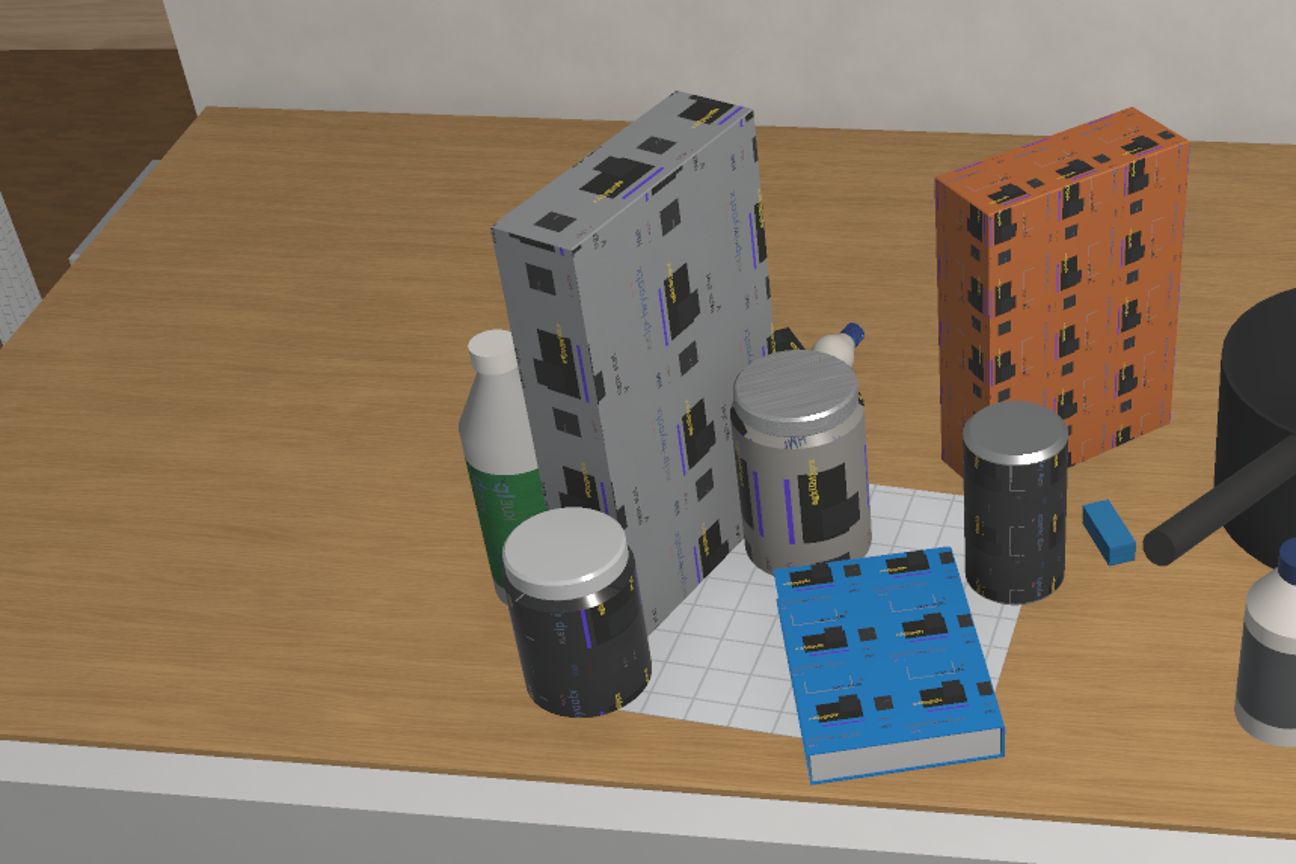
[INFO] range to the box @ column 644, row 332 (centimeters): 115.4
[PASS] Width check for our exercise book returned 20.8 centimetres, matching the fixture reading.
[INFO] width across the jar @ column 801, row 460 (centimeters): 8.3
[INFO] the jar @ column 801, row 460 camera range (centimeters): 123.1
